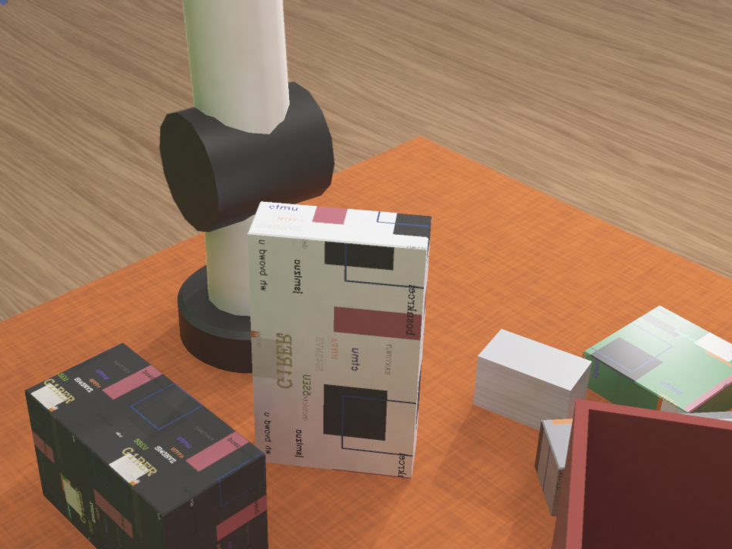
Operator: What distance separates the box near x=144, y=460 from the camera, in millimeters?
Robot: 583 millimetres
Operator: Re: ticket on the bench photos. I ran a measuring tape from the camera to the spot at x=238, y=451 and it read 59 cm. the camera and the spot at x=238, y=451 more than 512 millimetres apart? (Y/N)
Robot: Y
